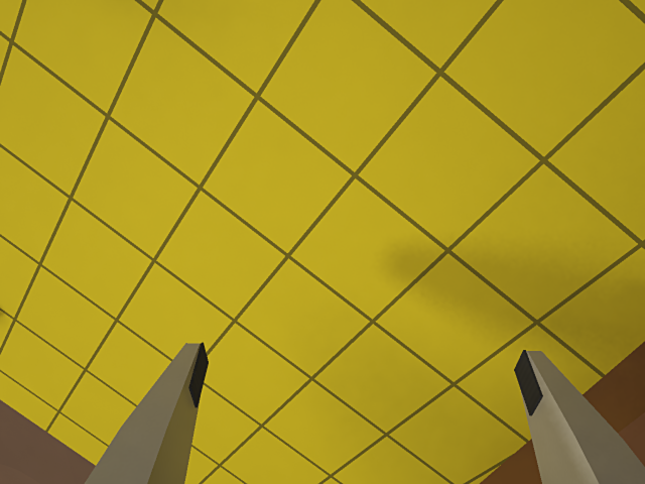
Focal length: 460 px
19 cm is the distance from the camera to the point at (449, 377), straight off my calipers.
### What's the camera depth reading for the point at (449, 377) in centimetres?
19

